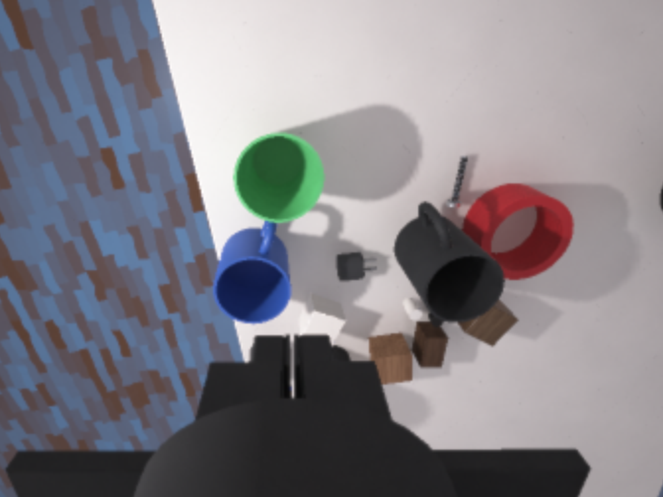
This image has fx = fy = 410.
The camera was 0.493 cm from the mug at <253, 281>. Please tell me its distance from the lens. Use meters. Roughly 0.493 meters. The 0.493 cm figure must have the wrong number or unit.
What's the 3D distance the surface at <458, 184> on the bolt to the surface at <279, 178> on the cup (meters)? Around 0.197 meters.
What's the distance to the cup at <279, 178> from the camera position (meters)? Around 0.446 meters.
